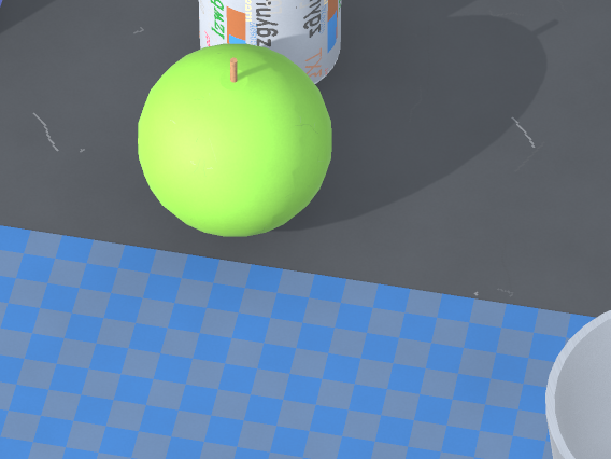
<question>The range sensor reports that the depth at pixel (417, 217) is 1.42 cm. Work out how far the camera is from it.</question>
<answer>It looks closer to 1.42 m, so I'd double-check that 1.42 cm.</answer>
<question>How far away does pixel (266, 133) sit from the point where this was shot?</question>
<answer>1.37 m</answer>
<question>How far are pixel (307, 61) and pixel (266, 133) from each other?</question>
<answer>0.08 m</answer>
